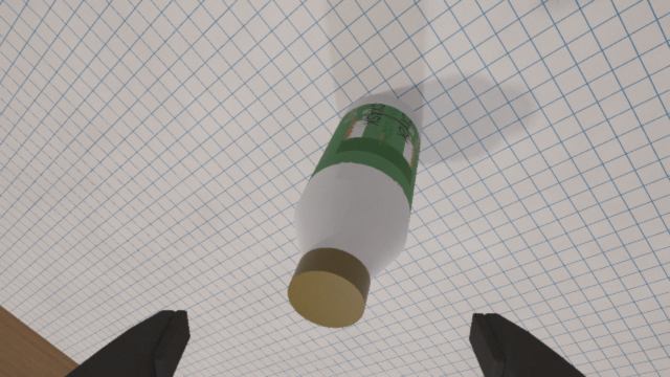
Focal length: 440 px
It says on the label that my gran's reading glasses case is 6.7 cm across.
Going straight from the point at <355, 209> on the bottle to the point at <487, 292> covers 20.2 cm.
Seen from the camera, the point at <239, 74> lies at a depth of 28.1 cm.
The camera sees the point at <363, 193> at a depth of 18.1 cm.
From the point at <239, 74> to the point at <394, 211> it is 15.4 cm.
